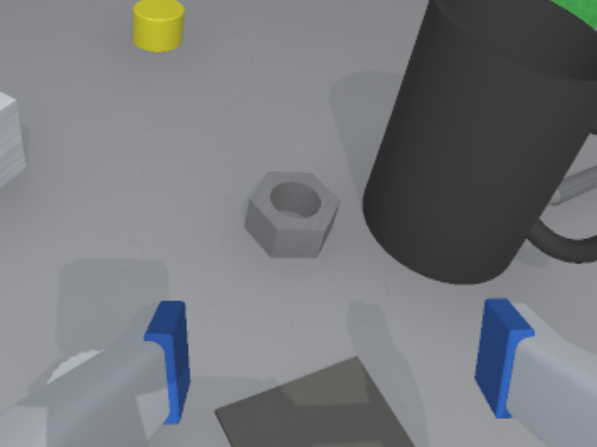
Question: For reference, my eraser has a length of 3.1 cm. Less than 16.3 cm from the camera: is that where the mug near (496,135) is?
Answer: No.

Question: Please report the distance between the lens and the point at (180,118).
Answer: I'd say 29.4 cm.

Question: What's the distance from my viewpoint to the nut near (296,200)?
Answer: Around 25.8 cm.

